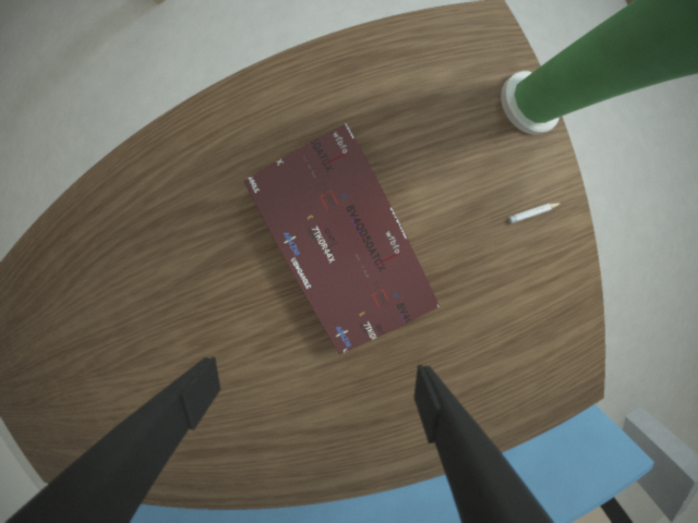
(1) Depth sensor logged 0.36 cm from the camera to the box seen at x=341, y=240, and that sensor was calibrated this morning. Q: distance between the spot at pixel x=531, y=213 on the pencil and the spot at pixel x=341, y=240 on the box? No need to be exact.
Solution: 0.26 metres.
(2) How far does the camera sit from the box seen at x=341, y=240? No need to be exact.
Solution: Roughly 0.36 metres. The 0.36 cm figure must have the wrong number or unit.
